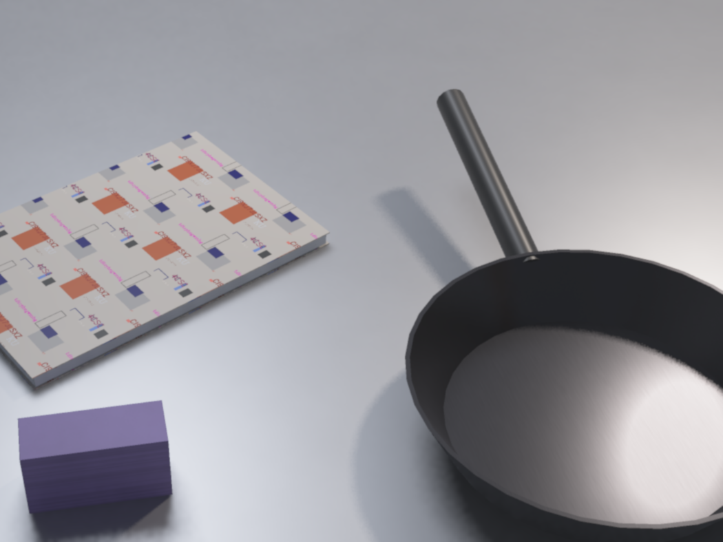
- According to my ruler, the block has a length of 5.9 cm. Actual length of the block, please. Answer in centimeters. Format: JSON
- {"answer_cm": 5.9}
